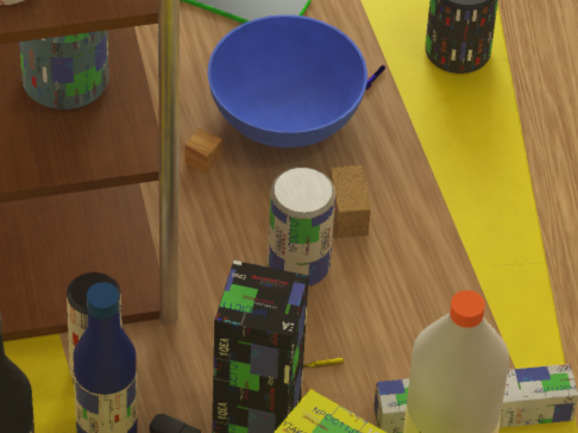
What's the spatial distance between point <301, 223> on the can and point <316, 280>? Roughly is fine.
Close to 0.1 meters.
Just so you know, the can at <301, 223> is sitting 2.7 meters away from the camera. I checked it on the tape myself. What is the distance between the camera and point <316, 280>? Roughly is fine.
2.8 meters.
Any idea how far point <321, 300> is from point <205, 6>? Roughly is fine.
I get 0.4 meters.
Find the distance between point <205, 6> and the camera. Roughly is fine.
3 meters.
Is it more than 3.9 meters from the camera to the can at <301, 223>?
no
